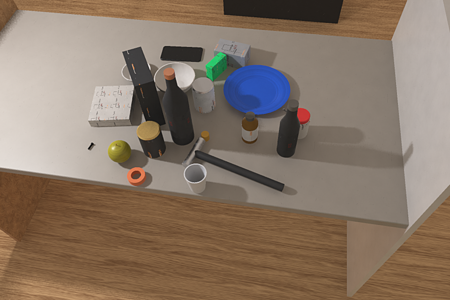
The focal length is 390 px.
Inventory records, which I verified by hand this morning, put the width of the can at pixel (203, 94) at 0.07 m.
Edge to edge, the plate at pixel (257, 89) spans 0.24 m.
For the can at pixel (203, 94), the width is 0.07 m.
